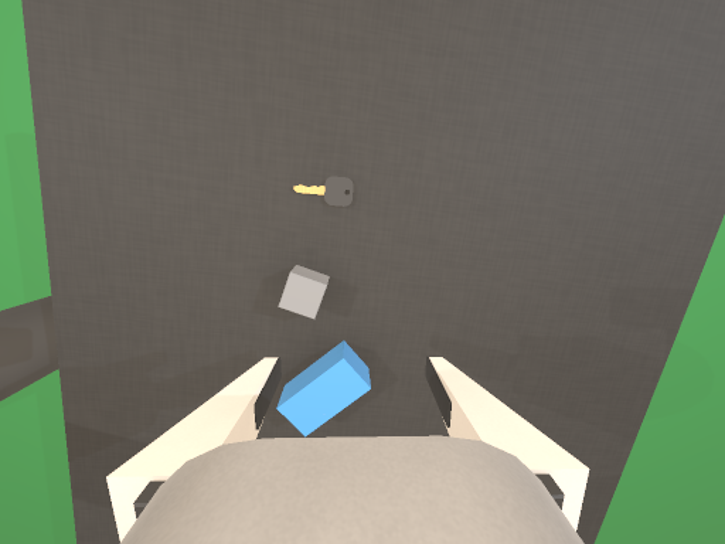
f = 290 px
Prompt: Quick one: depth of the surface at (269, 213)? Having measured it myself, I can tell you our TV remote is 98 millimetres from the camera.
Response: Roughly 228 millimetres.

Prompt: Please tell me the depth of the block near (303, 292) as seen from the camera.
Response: Approximately 214 millimetres.

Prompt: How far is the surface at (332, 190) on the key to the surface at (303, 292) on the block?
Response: Around 81 millimetres, point to point.

